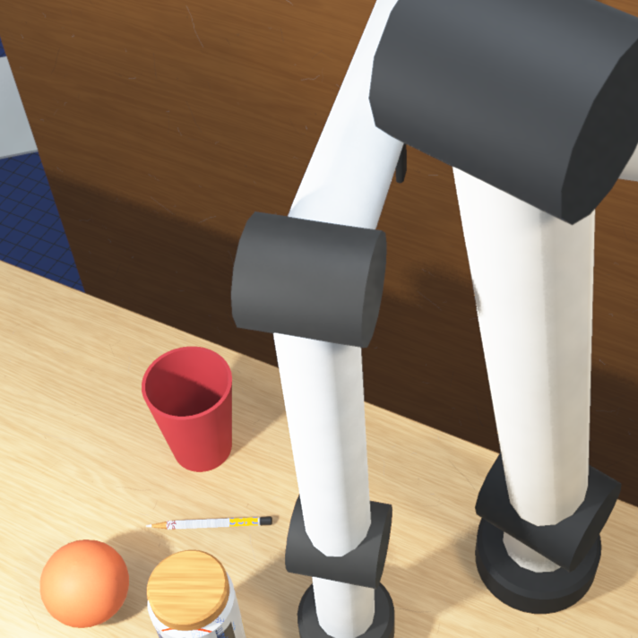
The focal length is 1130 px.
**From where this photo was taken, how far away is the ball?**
33 inches.

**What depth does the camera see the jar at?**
30.6 inches.

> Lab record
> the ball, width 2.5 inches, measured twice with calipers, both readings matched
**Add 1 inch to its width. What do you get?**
3.5 inches.

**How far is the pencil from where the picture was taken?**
36 inches.

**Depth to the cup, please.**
37.5 inches.

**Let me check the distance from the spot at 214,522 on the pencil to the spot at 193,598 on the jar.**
6.1 inches.

